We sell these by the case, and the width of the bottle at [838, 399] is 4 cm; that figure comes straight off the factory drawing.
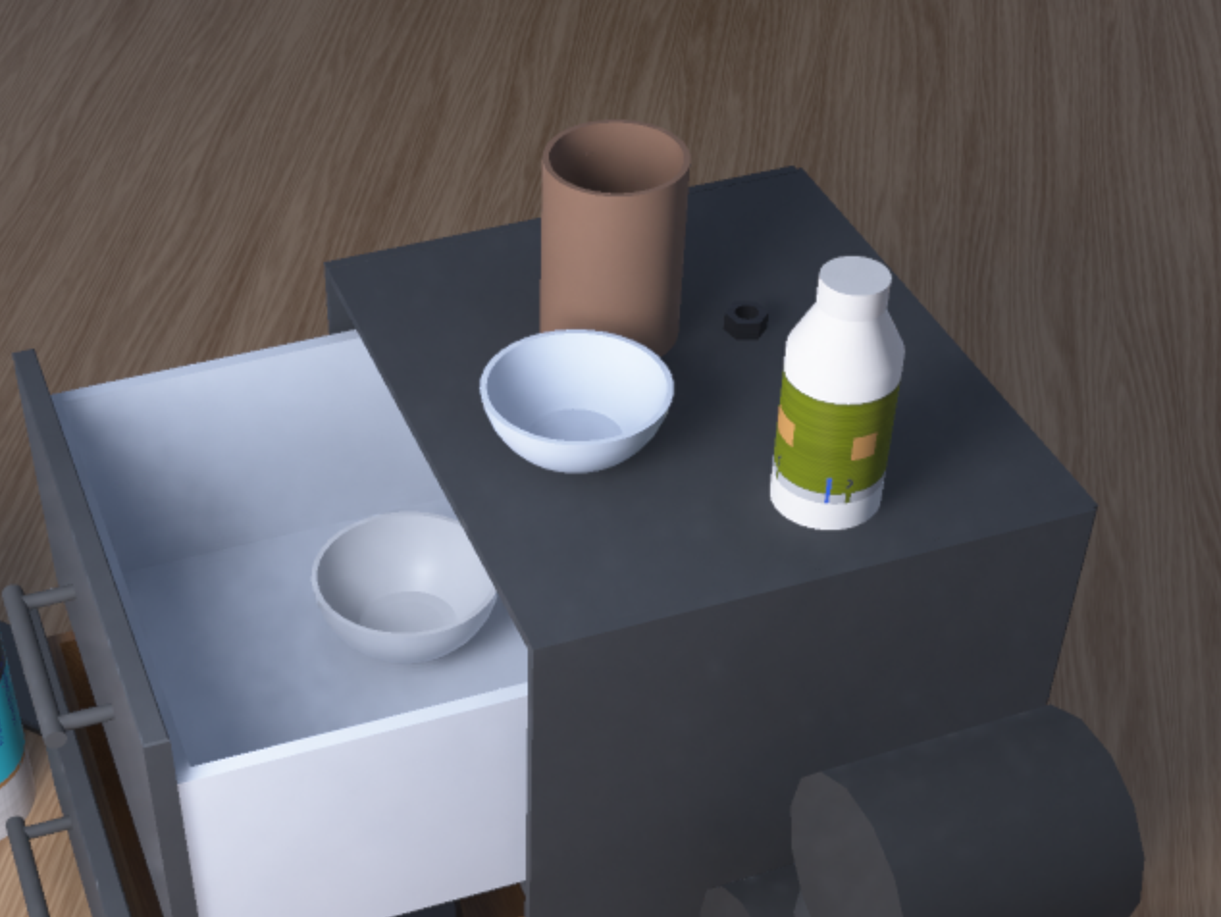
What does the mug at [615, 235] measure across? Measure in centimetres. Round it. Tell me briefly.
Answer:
5 cm
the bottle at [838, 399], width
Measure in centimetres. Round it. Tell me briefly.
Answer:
4 cm
